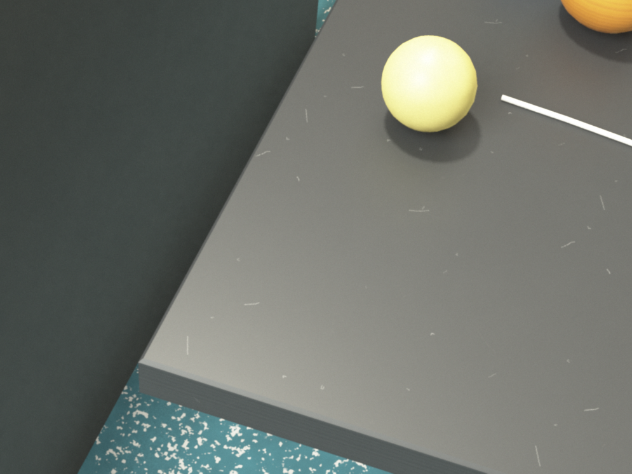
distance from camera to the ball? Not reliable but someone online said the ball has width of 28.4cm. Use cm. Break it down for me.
Real span ~ 5.5 cm
Edges: (382, 83), (476, 83)
Span in the image = 476 - 382 = 94 px
Focal length ~ 1300 px
Distance from the camera = focal length * real span / span in the image = 1300 * 5.5 / 94 = 76.1 cm
